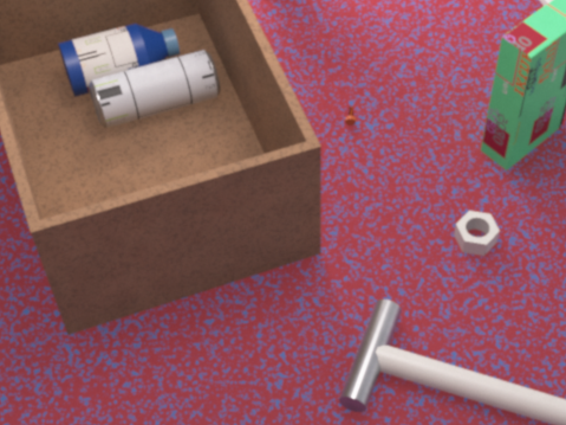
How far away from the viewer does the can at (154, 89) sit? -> About 120.2 centimetres.
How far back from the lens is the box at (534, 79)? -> About 108.7 centimetres.
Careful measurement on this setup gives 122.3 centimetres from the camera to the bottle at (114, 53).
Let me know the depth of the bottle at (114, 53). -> 122.3 centimetres.
